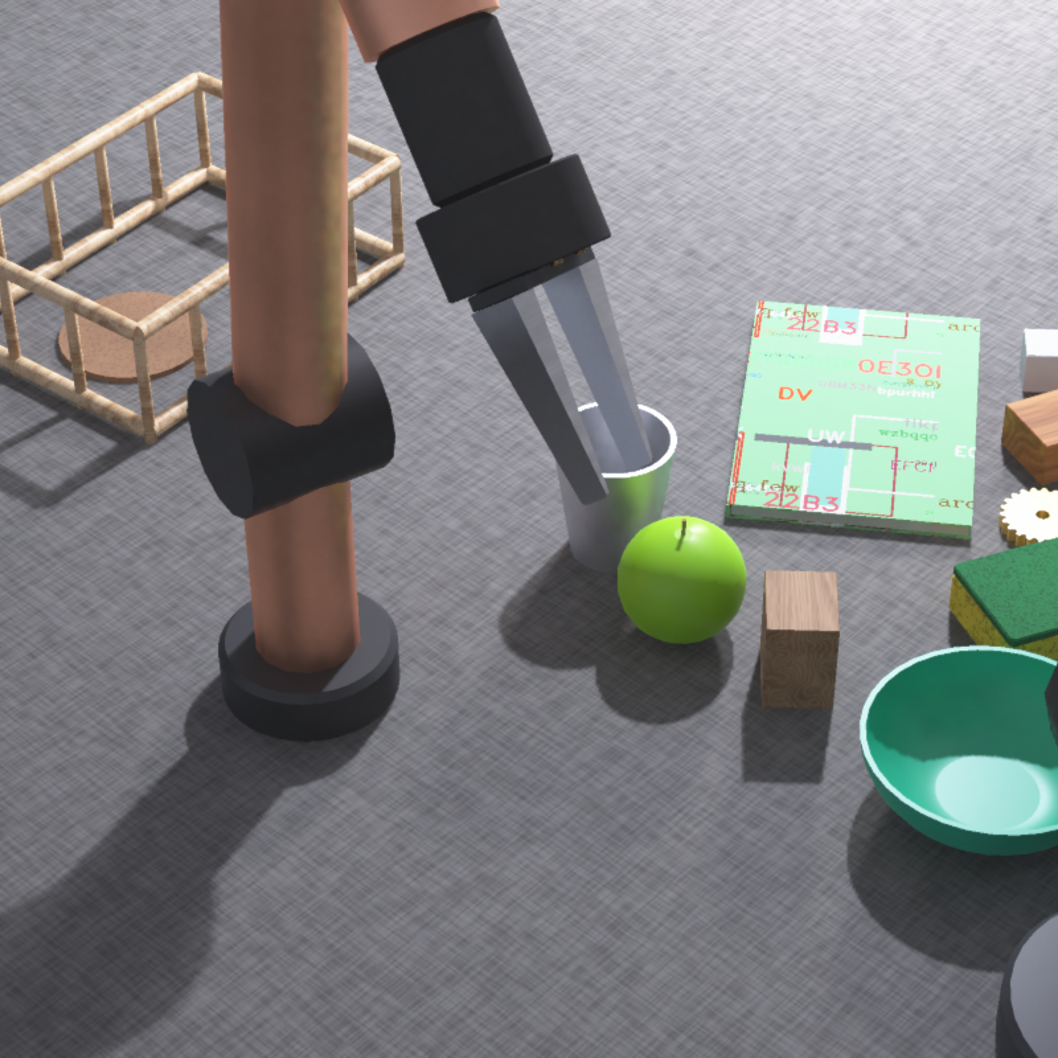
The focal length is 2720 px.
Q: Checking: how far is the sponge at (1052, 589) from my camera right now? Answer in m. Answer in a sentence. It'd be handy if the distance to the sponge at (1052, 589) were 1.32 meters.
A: It's about 1.51 meters away.
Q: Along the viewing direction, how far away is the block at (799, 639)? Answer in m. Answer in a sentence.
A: The block at (799, 639) sits about 1.45 meters away.
